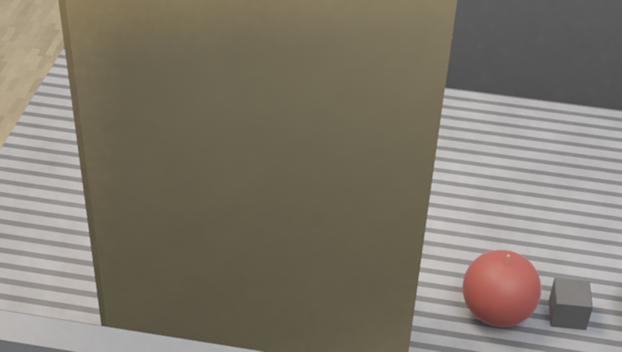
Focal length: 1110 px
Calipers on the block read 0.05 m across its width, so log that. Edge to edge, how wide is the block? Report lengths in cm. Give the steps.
Physical span ≈ 5.0 cm (as stated)
Answer: 5.0 cm
